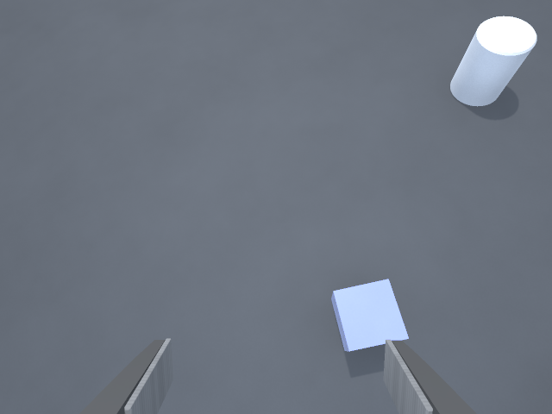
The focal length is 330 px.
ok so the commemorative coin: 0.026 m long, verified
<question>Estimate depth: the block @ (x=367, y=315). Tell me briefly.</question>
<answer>The camera sees the block @ (x=367, y=315) at a depth of 0.152 m.</answer>
